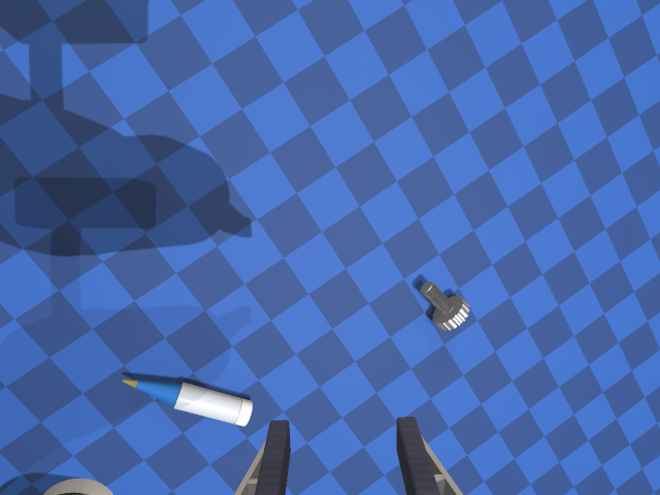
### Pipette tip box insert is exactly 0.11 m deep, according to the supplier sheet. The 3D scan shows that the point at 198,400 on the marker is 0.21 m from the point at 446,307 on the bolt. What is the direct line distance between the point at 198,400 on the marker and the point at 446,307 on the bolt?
0.21 m.

